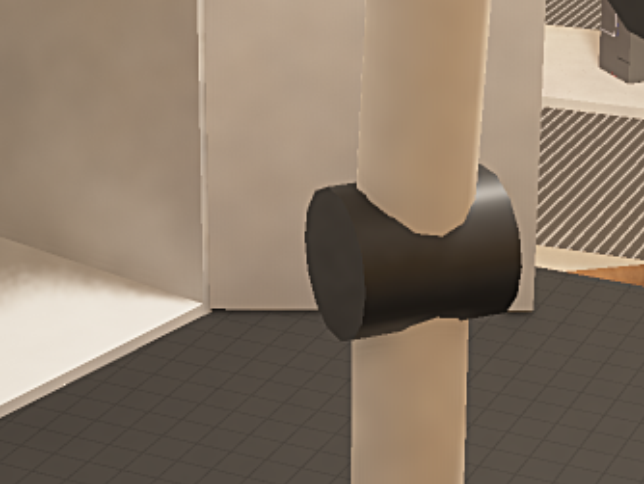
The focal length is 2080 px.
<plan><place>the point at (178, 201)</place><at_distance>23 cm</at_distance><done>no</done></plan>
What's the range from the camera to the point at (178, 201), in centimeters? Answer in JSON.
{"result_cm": 120.4}
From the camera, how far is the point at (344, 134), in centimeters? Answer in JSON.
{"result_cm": 117.8}
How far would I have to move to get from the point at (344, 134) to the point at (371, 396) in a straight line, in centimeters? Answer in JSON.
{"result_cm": 34.6}
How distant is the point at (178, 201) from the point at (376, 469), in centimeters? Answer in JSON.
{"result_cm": 37.3}
